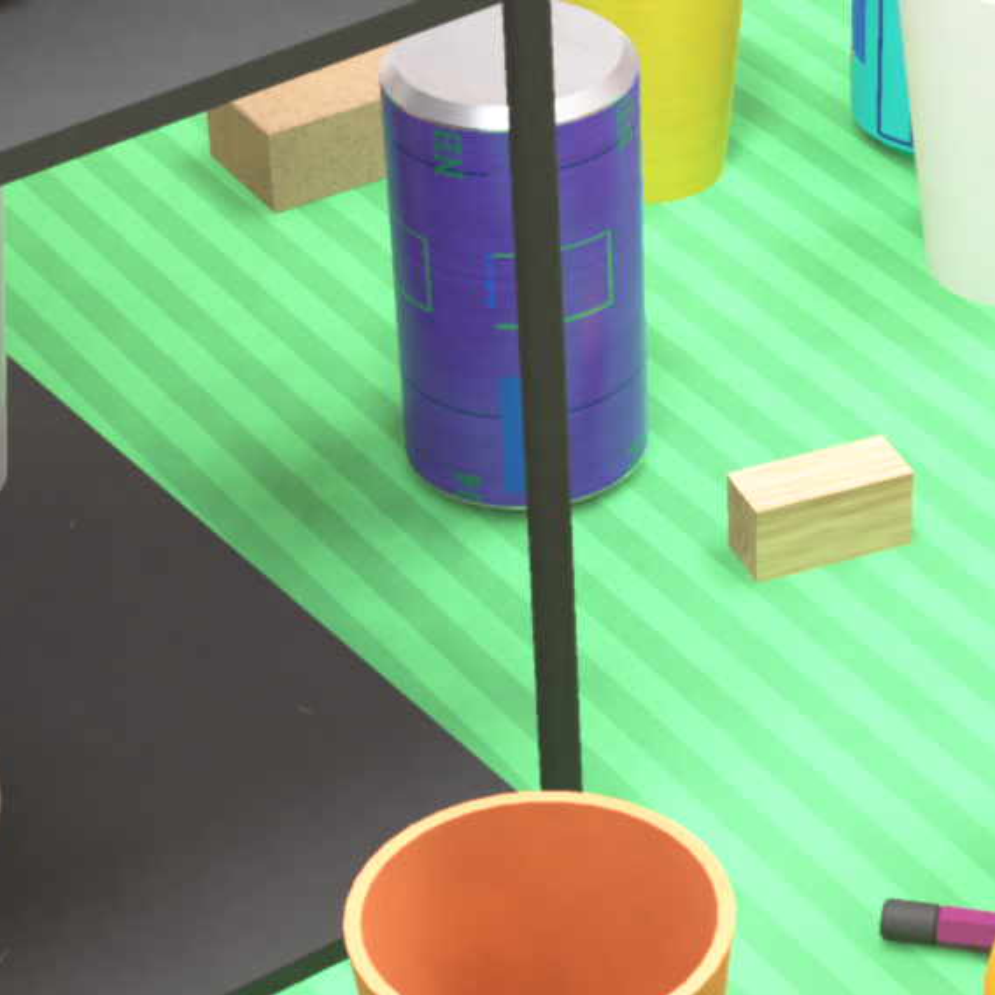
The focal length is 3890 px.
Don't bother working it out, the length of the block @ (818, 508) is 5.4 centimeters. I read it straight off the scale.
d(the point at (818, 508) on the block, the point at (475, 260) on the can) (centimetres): 12
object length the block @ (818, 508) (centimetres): 5.4
